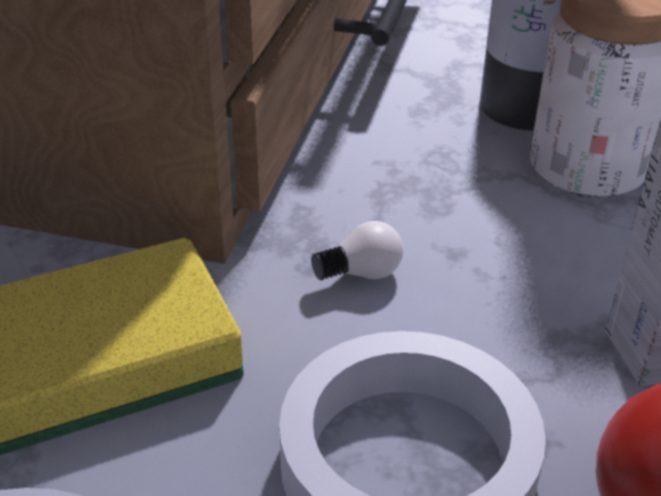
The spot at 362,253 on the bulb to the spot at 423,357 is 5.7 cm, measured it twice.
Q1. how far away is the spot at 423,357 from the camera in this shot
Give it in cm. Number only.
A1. 30.6

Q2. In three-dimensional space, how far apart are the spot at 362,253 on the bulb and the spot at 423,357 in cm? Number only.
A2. 5.7

